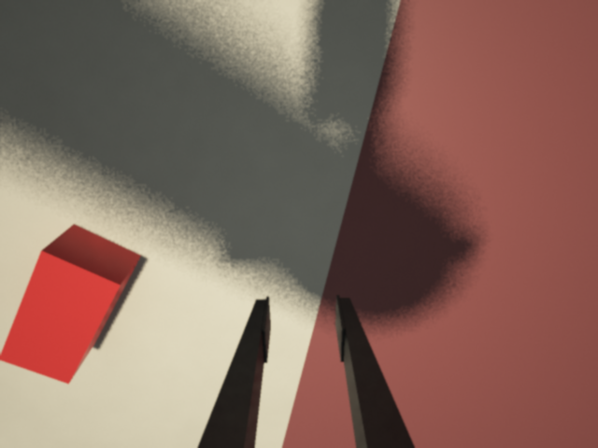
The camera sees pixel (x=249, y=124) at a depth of 0.15 m.
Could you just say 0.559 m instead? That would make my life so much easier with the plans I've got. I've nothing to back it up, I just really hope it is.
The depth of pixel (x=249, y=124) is 0.15 m.
